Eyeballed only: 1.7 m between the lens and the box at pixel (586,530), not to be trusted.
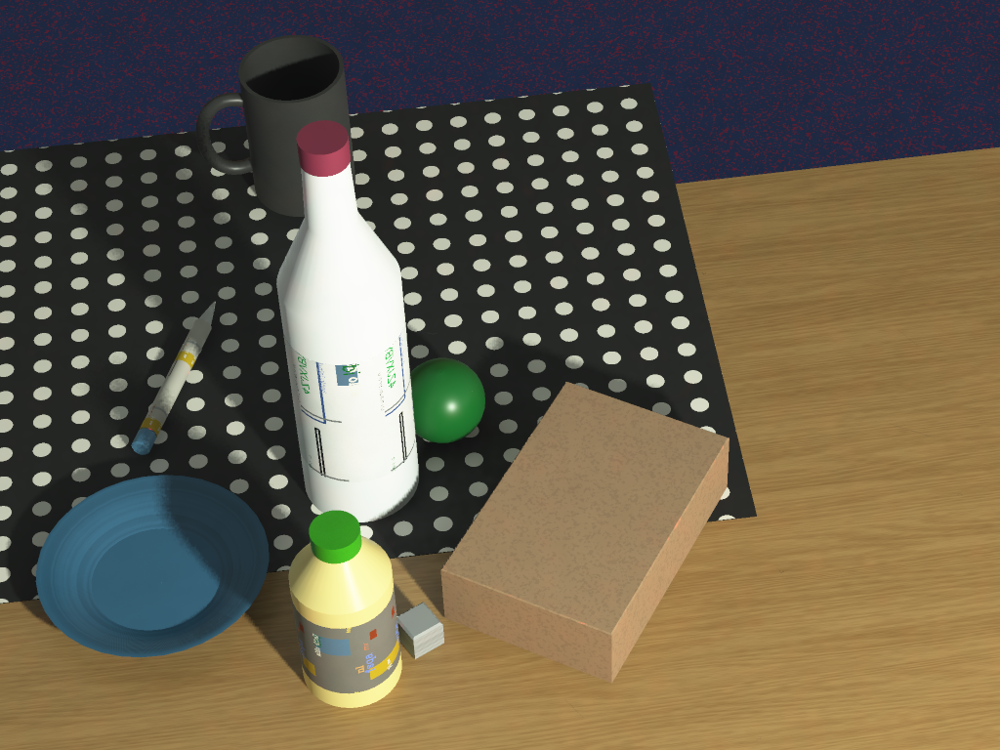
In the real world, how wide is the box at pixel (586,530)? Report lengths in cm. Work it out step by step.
Depth ~ 160.6 cm
Edges: (502, 478), (673, 578)
Size in pixels = sqrt((673 - 502)**2 + (578 - 478)**2) = 198 px
Focal length ~ 2540 px
Physical size = depth * size in pixels / focal length = 160.6 * 198 / 2540 = 12.5 cm
